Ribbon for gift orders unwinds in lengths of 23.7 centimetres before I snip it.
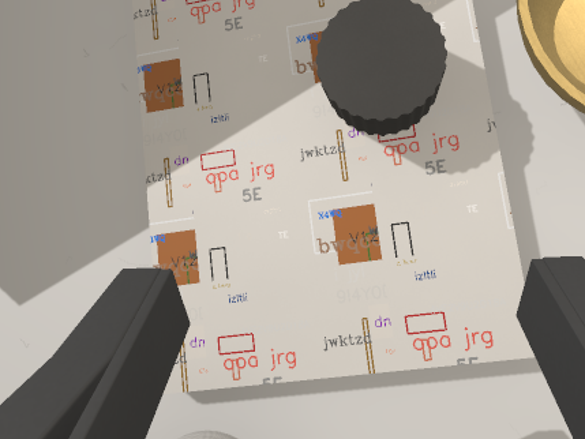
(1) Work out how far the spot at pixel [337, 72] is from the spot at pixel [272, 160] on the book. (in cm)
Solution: That's roughly 4.8 cm.
